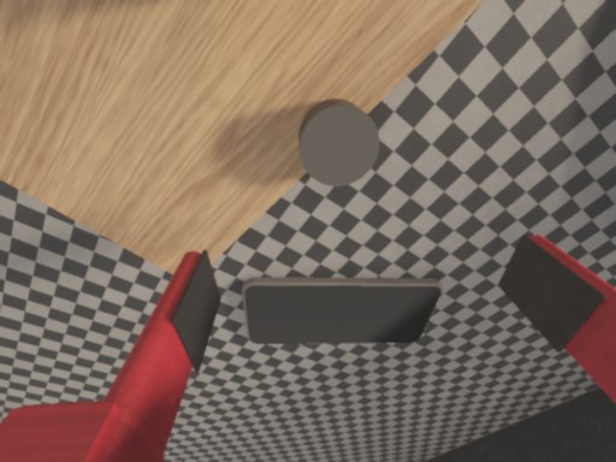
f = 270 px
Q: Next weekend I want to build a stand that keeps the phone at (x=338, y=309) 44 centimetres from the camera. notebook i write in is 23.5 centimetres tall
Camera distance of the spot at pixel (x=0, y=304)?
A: 20.4 centimetres
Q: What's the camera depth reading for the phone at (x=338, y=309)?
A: 21.3 centimetres
